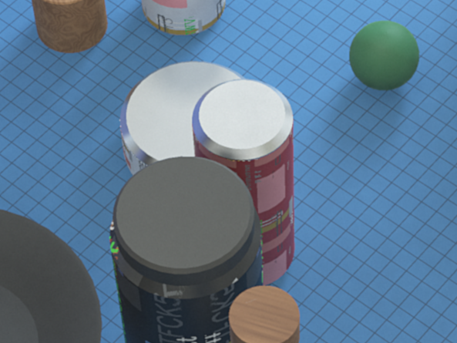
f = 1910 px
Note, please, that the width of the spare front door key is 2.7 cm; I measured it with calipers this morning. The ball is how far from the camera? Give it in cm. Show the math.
True size ≈ 4.2 cm
Endpoints: (349, 55), (418, 55)
Apparent size = 418 − 349 = 69 px
Distance = focal length × true size / apparent size = 1910 × 4.2 / 69 = 116.3 cm
